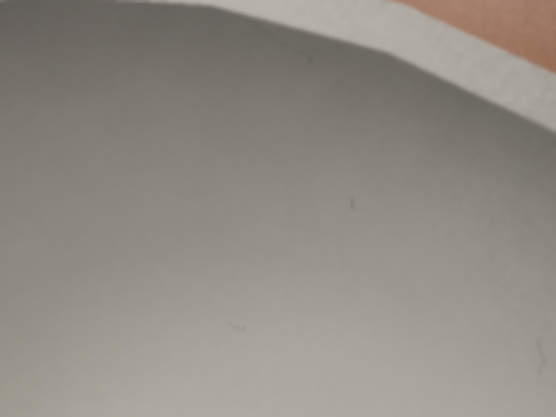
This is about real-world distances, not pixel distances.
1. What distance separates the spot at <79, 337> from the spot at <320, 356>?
24 millimetres
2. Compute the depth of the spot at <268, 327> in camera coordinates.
130 millimetres
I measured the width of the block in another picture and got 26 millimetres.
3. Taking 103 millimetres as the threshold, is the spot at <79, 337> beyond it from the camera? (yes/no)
yes
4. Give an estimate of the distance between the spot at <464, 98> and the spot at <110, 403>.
62 millimetres
